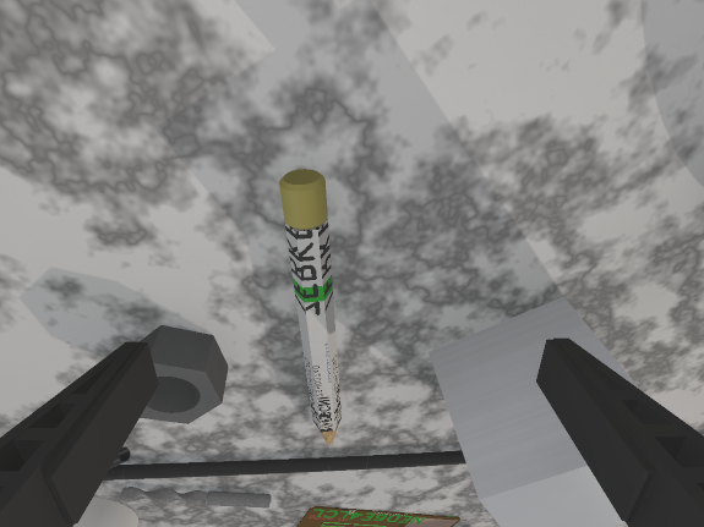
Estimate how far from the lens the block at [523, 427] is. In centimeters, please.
Roughly 10.4 cm.
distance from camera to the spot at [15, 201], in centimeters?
About 8.6 cm.
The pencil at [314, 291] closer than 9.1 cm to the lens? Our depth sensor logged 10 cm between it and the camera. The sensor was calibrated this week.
no
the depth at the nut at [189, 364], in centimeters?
The camera is 10.7 cm from the nut at [189, 364].
